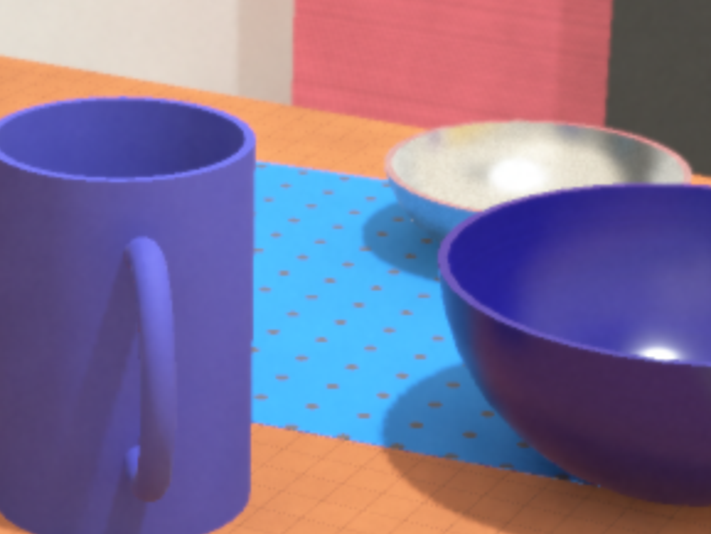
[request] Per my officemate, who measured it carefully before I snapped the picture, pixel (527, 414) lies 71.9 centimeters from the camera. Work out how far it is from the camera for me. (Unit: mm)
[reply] 719
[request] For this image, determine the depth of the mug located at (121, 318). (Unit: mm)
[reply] 685
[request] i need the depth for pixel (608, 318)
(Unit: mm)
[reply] 807
